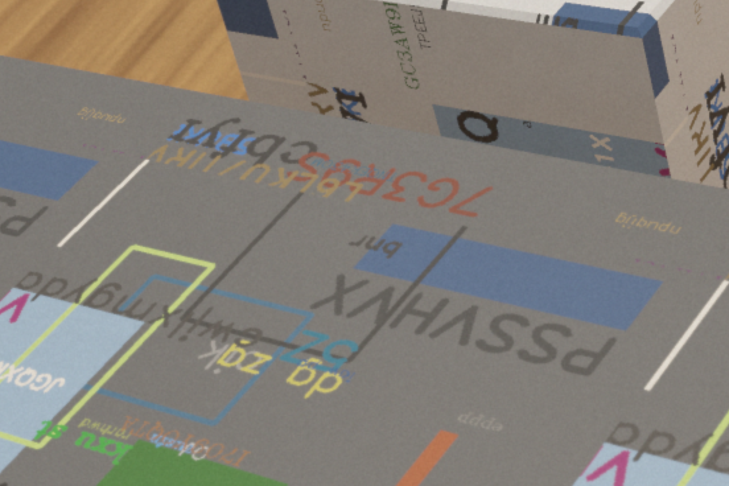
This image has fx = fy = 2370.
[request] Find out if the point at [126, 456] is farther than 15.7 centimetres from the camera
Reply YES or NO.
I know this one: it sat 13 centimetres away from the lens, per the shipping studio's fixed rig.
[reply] NO.
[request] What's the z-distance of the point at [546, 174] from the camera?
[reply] ~14.1 centimetres.
